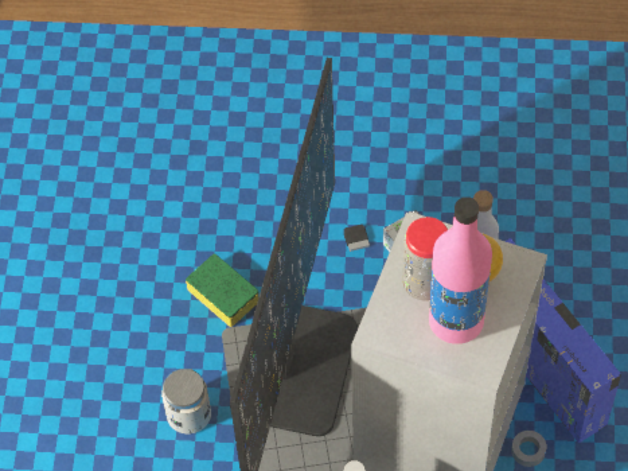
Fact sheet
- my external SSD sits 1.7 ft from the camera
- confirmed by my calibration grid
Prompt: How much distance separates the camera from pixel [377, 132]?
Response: 10.5 ft

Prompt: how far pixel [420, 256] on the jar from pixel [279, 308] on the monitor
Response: 1 ft

